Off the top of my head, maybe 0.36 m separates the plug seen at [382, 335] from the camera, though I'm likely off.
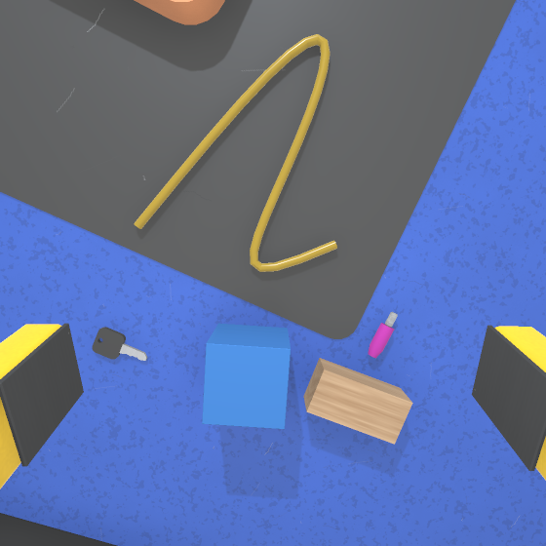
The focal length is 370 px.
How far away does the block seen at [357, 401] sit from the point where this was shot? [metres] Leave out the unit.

0.257

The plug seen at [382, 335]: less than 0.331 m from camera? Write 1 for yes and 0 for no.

1

